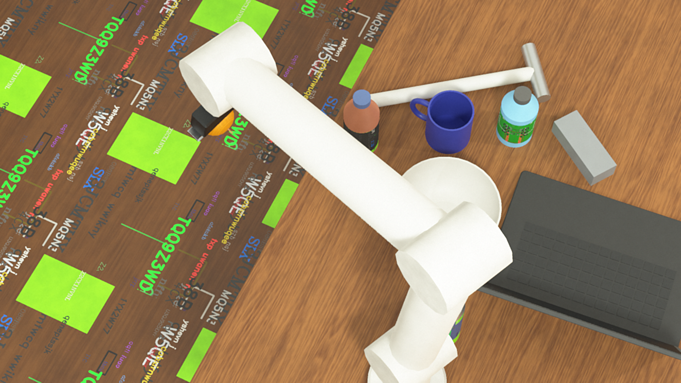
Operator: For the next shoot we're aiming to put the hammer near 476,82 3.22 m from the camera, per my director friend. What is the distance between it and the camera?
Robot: About 2.52 m
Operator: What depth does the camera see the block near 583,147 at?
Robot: About 2.45 m
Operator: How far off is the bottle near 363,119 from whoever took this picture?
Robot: About 2.37 m
